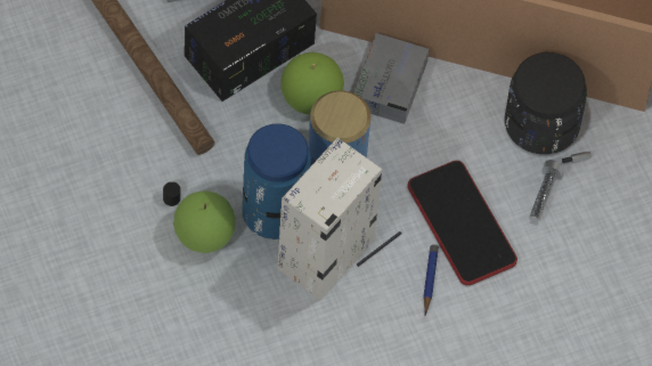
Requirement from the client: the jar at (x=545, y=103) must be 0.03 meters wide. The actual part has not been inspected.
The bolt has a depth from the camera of 4.01 meters.
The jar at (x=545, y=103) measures 0.08 meters across.
